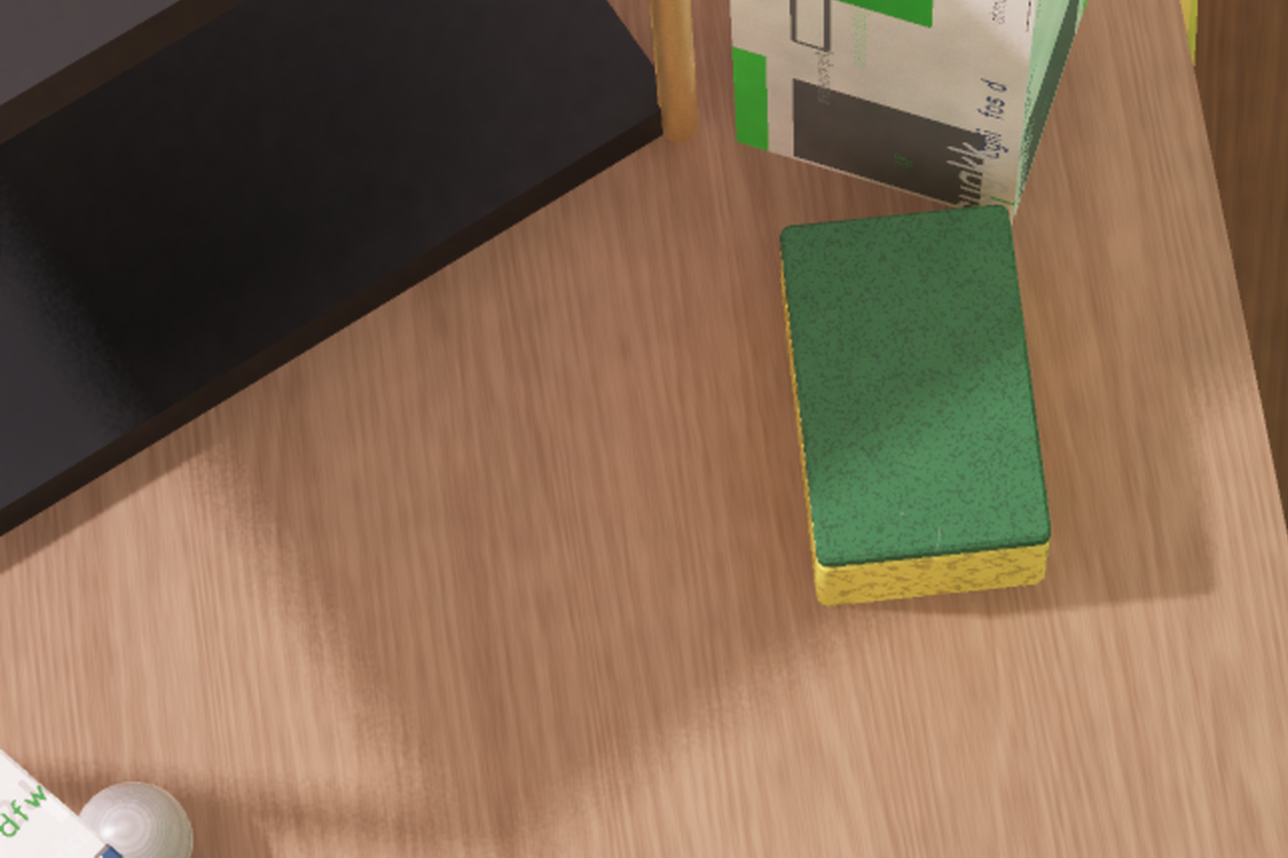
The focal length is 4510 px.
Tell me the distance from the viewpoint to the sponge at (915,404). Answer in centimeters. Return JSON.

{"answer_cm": 109.6}

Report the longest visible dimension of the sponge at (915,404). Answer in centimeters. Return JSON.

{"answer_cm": 9.3}

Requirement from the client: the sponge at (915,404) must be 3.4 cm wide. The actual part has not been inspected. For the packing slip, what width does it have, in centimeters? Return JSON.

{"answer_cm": 5.8}

